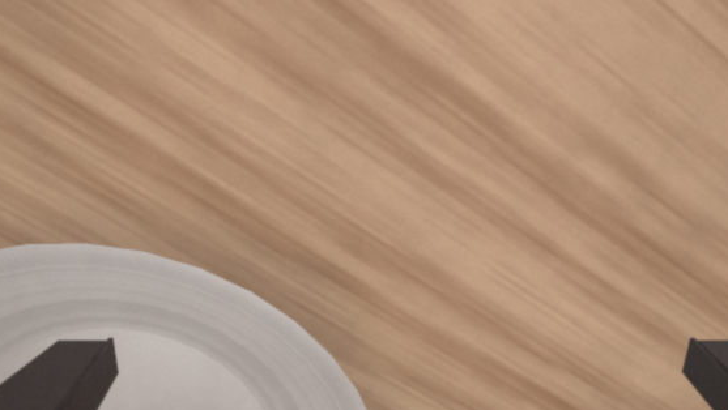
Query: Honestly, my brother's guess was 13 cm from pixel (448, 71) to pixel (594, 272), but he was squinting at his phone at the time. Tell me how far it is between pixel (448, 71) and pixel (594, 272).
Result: About 9.6 cm, straight-line.
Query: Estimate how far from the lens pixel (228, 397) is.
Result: The depth is 24.8 cm.
